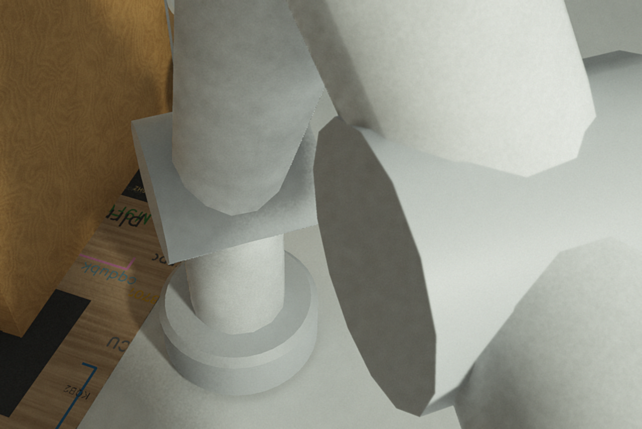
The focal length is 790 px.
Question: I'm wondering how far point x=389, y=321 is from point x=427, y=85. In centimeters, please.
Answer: Looks like 5.3 cm.

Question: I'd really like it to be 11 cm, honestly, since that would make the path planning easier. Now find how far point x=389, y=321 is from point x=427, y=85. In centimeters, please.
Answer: 5.3 cm or so.

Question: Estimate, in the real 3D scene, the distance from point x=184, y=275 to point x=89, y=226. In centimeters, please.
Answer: About 9.4 cm, straight-line.

